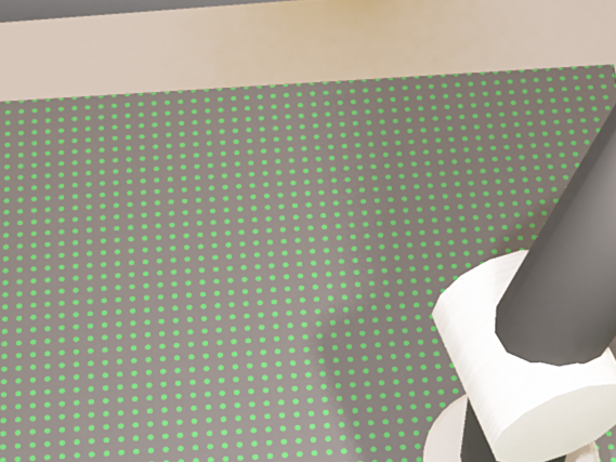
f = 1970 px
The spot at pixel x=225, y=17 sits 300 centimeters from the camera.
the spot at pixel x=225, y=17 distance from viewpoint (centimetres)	300
